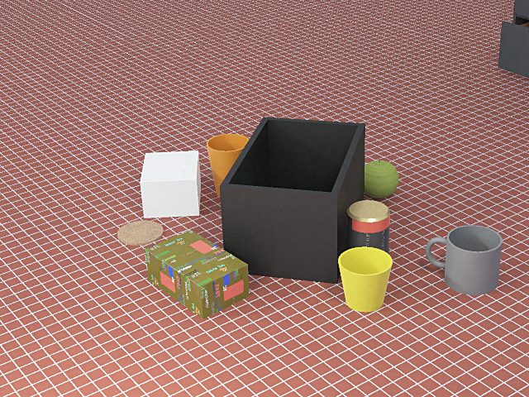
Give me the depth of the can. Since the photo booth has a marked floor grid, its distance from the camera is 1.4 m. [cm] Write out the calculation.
Depth = 140.0 cm (from the question)
So the depth is 140.0 cm.
